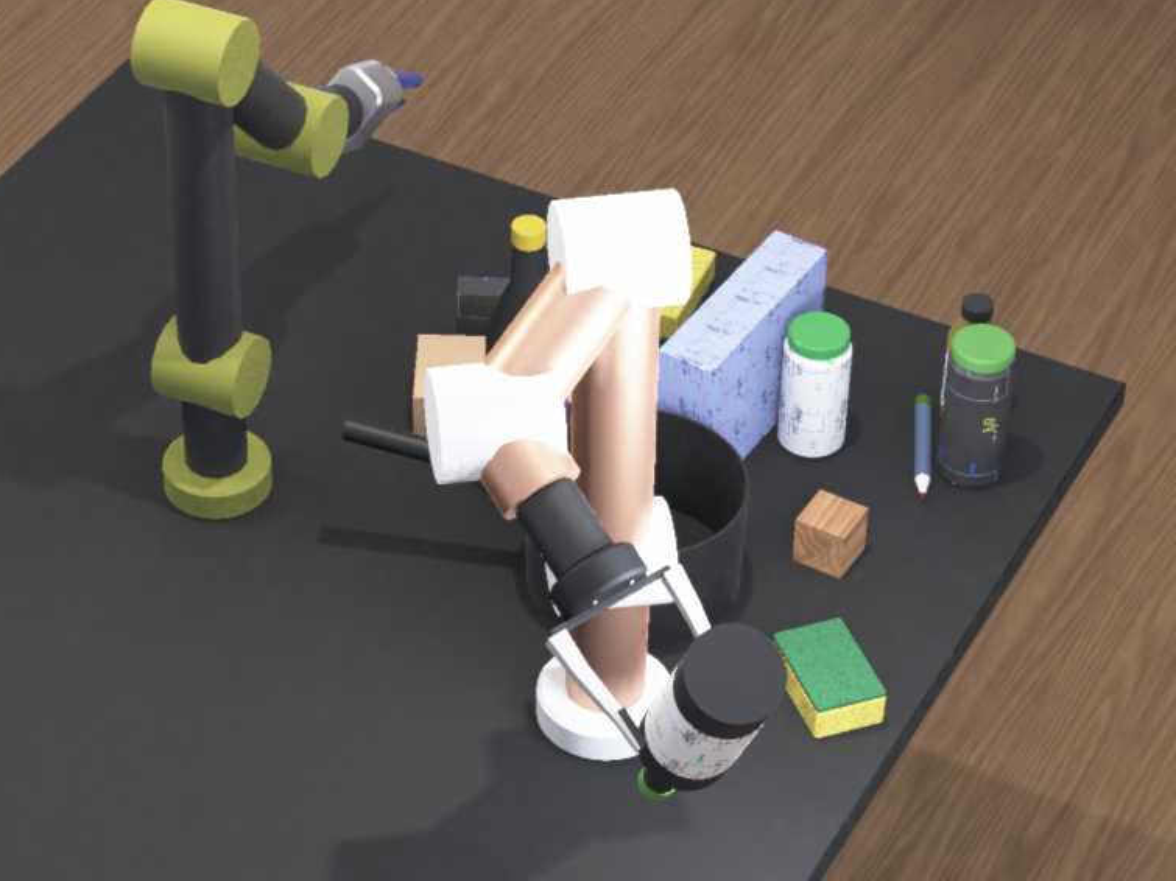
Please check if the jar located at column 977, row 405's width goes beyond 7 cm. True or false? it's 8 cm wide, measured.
True.

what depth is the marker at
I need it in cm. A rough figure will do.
Approx. 444 cm.

